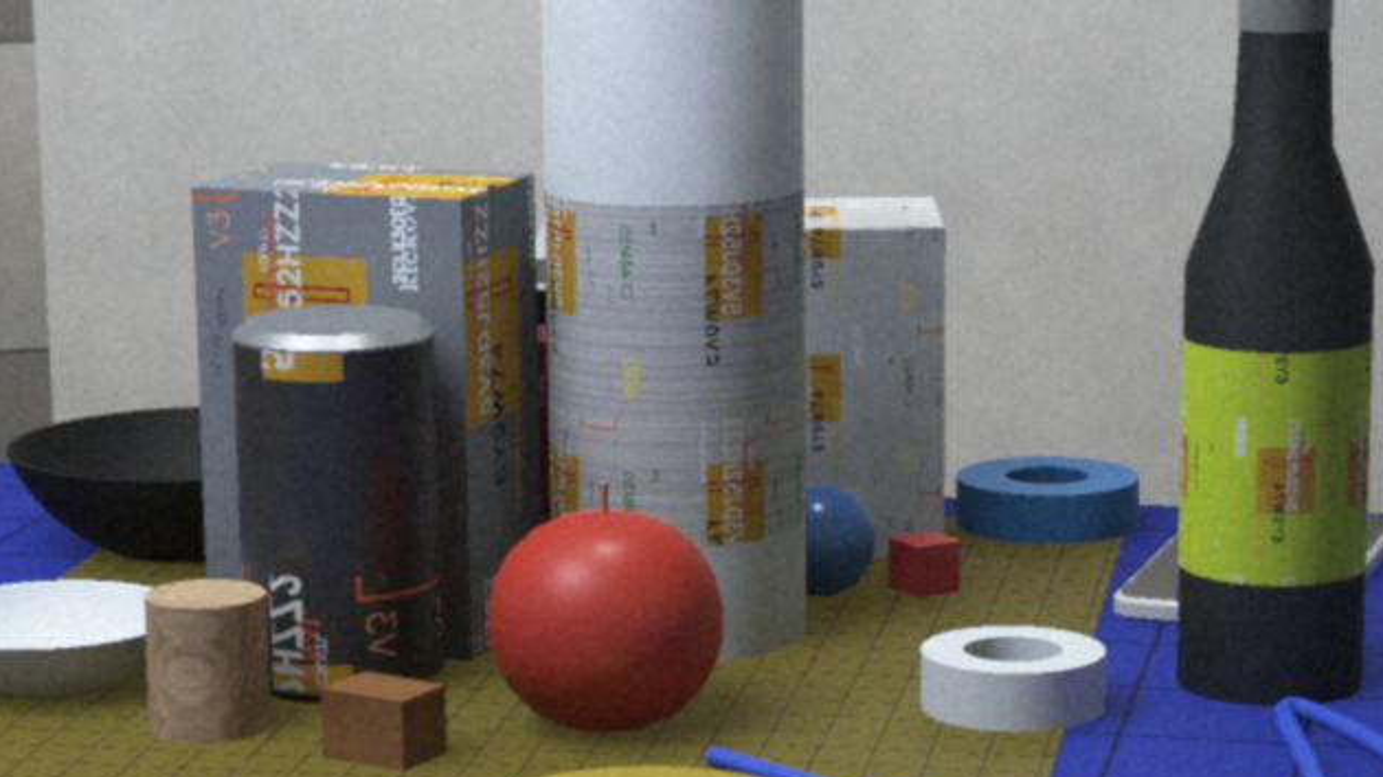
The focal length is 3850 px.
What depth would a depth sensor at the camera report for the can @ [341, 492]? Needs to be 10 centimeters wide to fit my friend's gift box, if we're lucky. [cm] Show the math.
Actual size ≈ 6.4 cm
Endpoints: (240, 507), (438, 500)
Apparent size = √((438 − 240)² + (507 − 500)²) = 198 px
Distance = focal length × actual size / apparent size = 3850 × 6.4 / 198 = 124.4 cm
